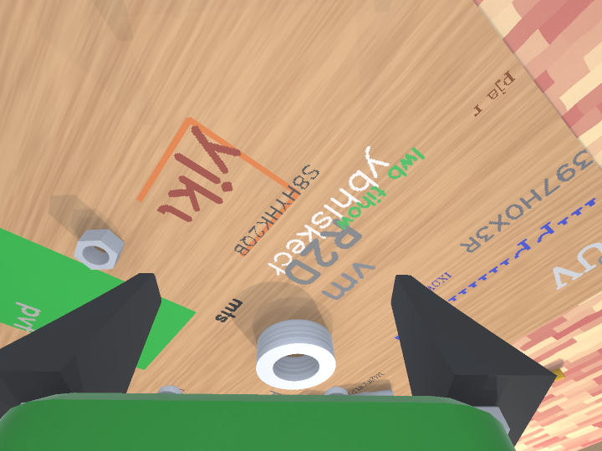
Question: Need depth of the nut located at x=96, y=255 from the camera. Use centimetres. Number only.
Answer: 18.2

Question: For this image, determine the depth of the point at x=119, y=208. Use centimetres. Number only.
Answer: 17

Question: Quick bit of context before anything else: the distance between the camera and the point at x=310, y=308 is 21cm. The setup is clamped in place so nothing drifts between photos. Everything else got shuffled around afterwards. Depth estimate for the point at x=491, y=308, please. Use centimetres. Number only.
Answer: 22.1

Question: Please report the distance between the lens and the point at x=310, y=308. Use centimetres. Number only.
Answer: 21

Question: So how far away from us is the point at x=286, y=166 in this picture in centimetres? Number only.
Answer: 15.4

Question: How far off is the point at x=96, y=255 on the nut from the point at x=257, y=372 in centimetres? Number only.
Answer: 11.9

